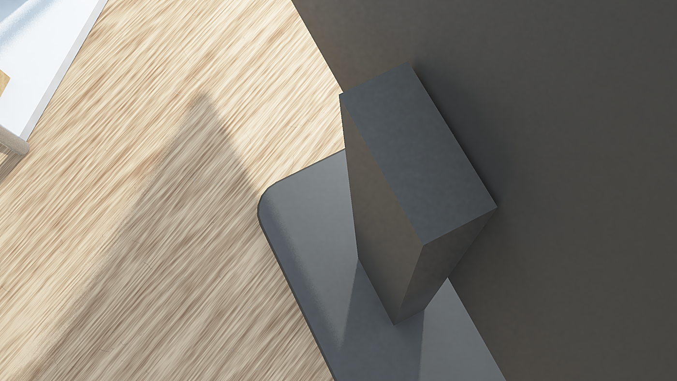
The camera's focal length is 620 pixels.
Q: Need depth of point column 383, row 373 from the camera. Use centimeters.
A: 42.8 centimeters.
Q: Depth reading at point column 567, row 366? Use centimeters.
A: 19.5 centimeters.
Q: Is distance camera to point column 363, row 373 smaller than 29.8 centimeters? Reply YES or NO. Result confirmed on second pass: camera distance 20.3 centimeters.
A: YES.
